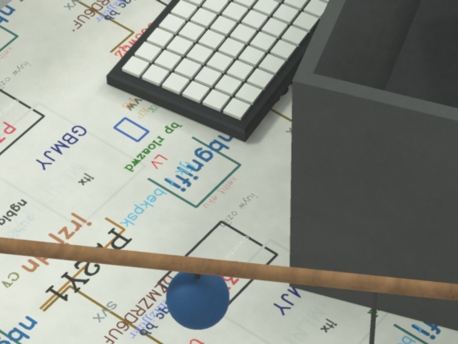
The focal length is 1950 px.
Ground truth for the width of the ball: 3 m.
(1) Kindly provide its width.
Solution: It looks closer to 0.039 m, so I'd double-check that 3 m.
